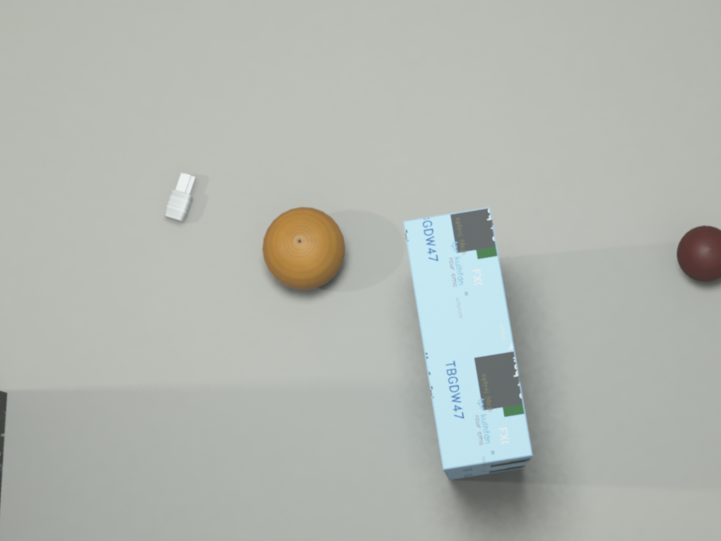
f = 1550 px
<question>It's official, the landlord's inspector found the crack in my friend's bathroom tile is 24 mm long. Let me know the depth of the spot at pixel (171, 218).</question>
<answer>~1222 mm</answer>
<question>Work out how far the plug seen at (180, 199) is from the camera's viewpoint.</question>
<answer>~1215 mm</answer>
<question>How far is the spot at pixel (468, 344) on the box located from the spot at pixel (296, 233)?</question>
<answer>~214 mm</answer>
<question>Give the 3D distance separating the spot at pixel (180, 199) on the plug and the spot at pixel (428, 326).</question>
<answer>~298 mm</answer>
